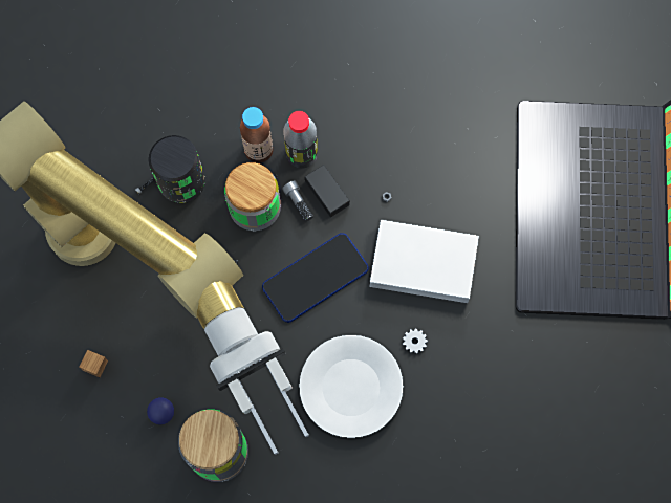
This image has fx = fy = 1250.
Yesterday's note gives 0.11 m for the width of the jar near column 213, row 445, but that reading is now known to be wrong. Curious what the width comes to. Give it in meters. 0.09
